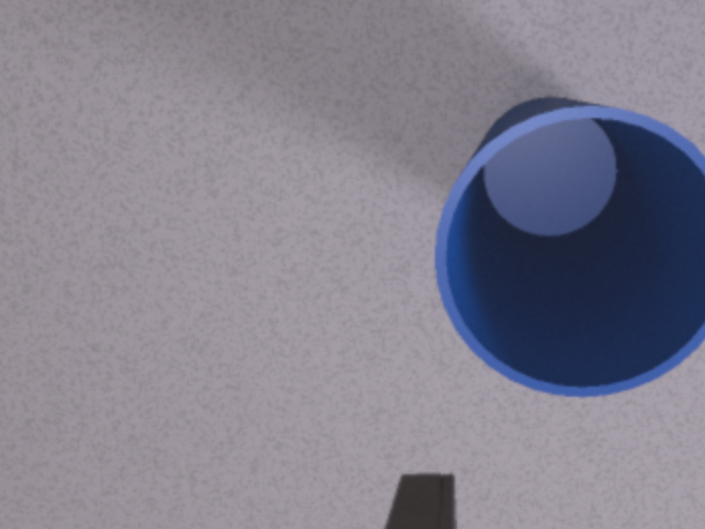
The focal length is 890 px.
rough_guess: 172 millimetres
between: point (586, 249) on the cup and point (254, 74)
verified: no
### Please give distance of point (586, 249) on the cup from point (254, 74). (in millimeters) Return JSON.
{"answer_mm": 138}

